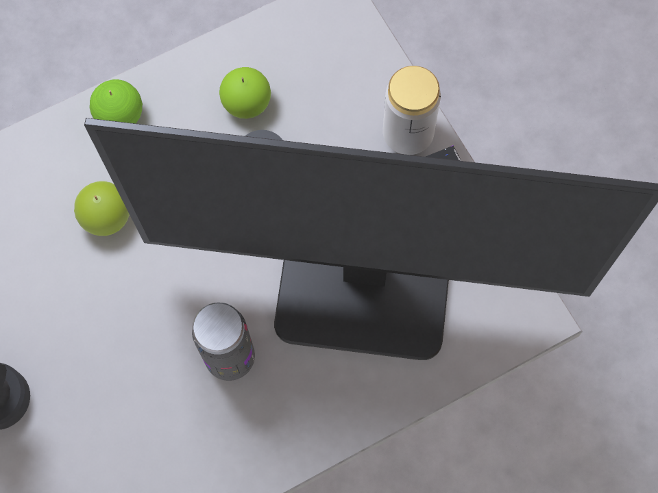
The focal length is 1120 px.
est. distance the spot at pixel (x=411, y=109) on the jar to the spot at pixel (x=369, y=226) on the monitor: 0.243 meters.
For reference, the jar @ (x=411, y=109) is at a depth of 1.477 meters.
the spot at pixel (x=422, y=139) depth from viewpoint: 1.562 meters.
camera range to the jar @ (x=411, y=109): 1.477 meters.
